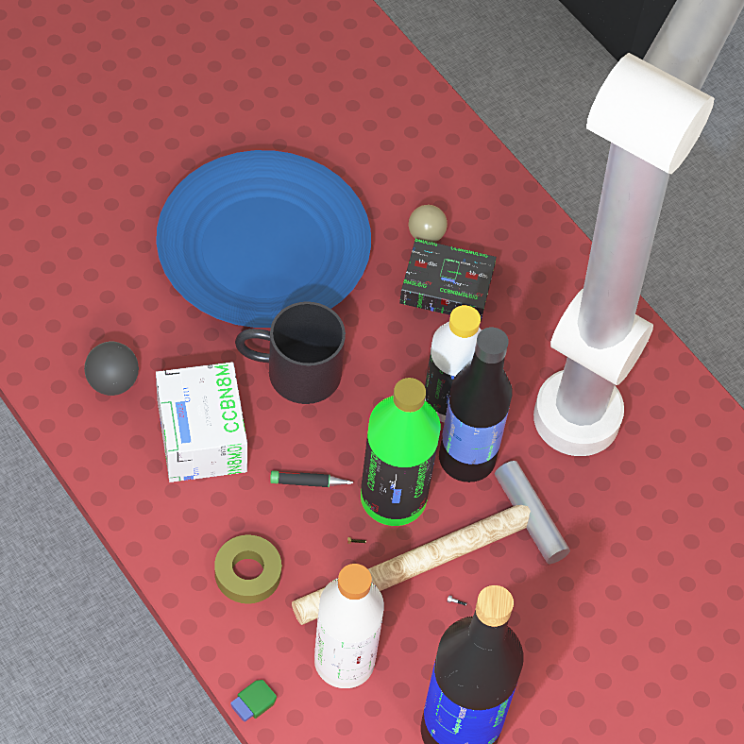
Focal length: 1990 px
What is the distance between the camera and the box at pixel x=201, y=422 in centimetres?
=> 201cm
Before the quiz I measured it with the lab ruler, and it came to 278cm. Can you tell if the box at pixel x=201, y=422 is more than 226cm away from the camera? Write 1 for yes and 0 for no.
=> 1
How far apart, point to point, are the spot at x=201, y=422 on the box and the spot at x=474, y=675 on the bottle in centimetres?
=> 60cm
